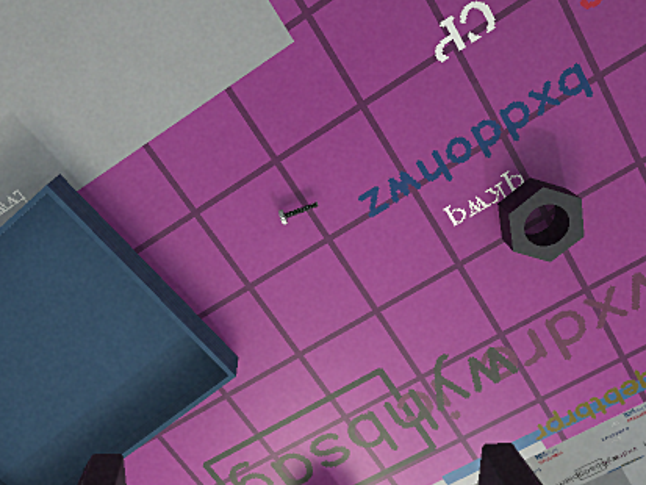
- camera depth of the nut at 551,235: 32.2 cm.
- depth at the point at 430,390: 35.9 cm.
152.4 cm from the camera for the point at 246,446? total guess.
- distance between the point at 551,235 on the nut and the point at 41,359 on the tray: 26.2 cm.
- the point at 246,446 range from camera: 36.5 cm.
